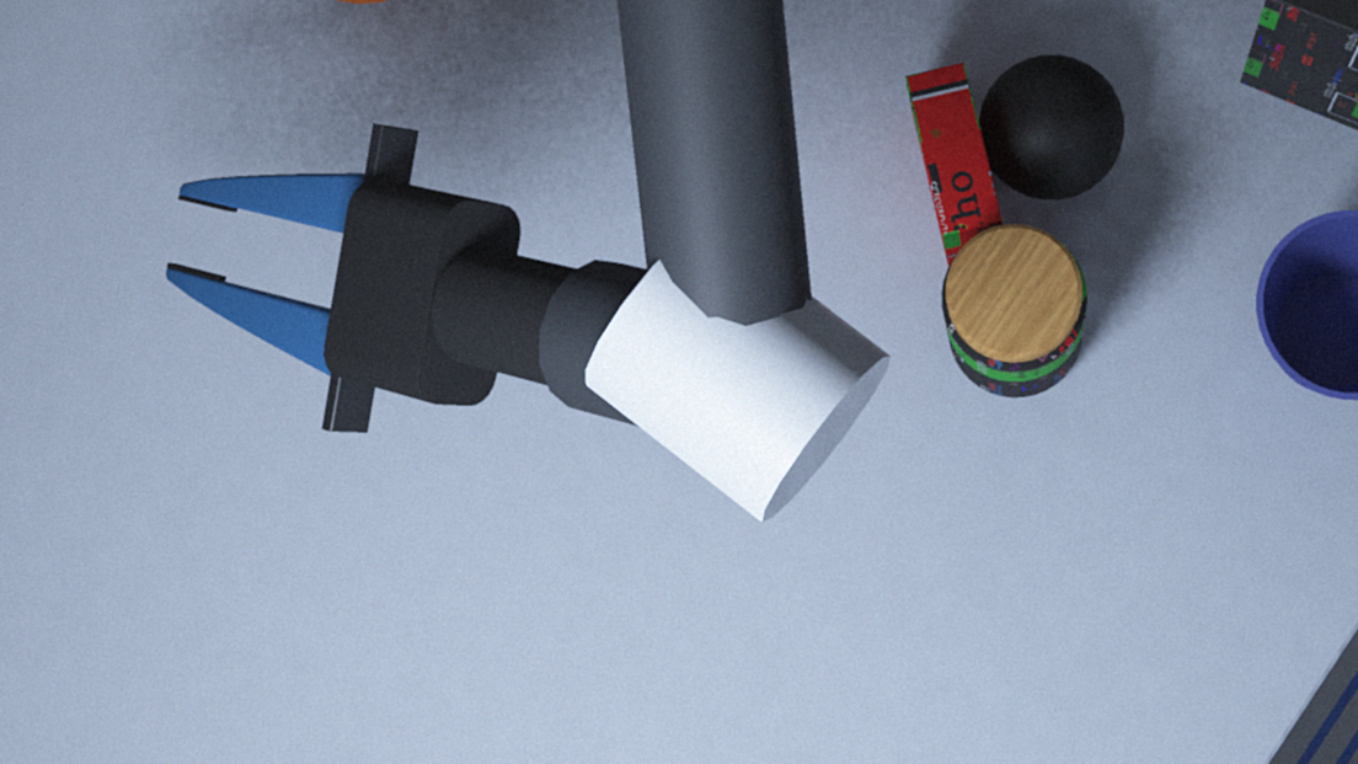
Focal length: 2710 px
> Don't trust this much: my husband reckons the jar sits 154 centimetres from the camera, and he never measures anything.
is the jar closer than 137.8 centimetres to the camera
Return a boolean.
True
